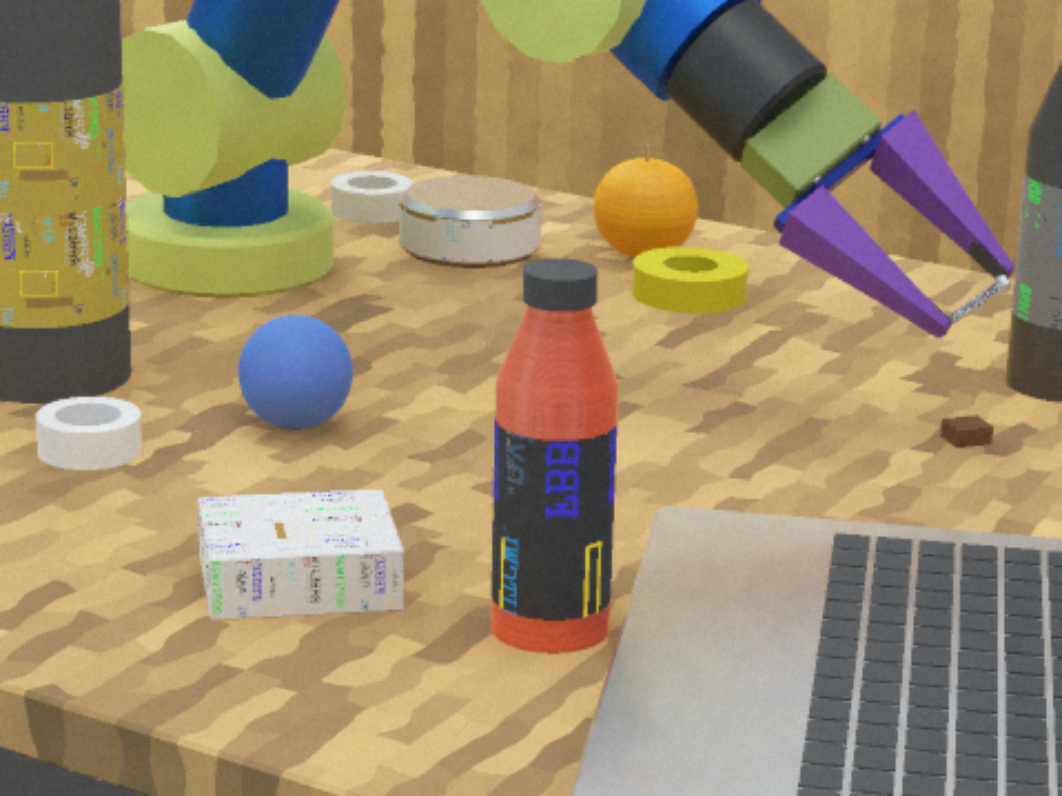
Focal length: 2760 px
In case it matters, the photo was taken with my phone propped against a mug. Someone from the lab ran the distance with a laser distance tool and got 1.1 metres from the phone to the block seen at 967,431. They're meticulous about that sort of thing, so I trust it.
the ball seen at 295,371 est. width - 0.043 metres
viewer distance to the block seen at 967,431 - 1.1 metres
